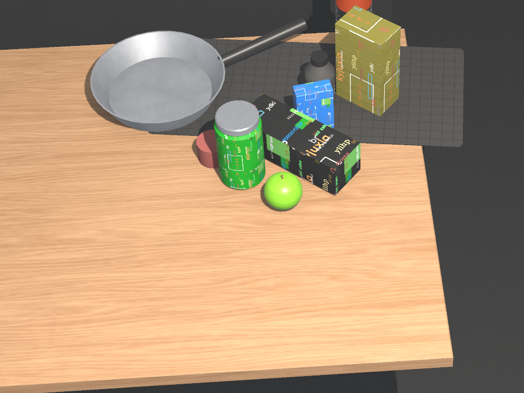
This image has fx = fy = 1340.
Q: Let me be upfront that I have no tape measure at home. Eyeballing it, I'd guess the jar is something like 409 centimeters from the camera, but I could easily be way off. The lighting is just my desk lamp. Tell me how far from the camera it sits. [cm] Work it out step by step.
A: Real span ≈ 7.5 cm
Edges: (216, 146), (262, 143)
Apparent span = √((262 − 216)² + (146 − 143)²) = 46 px
Depth = focal length × real span / apparent span = 1340 × 7.5 / 46 = 218.5 cm
